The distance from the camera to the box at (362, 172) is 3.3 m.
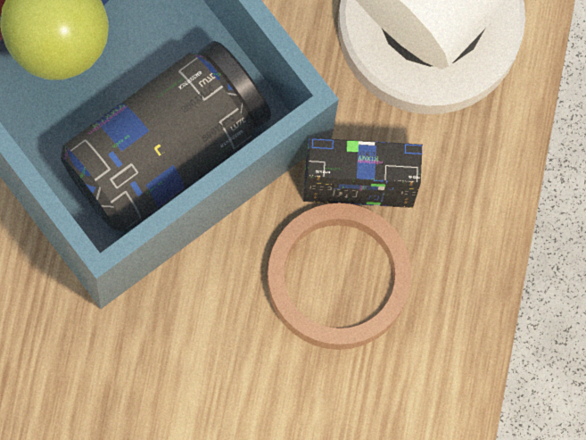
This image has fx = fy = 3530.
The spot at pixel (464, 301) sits 3.4 m from the camera.
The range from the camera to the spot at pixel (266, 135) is 3.25 m.
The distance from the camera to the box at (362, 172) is 3.3 m.
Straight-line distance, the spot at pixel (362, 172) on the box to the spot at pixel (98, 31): 0.28 m.
